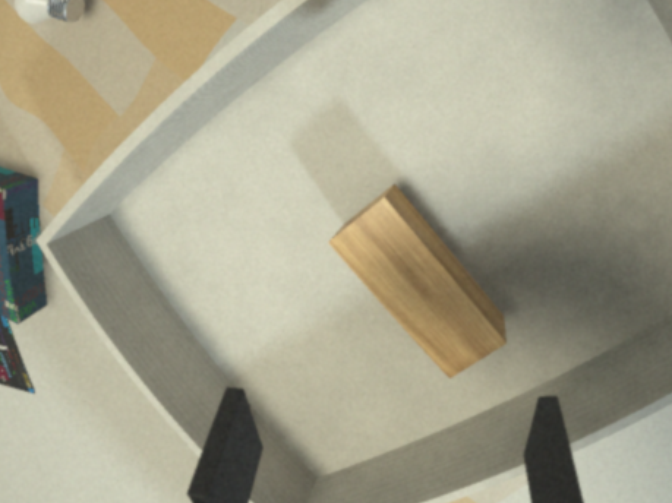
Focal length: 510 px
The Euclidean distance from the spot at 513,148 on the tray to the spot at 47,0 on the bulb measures 220 millimetres.
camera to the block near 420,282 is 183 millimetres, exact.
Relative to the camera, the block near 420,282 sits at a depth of 183 millimetres.
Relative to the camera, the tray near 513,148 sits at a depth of 179 millimetres.
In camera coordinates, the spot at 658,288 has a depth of 181 millimetres.
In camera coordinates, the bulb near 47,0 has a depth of 193 millimetres.
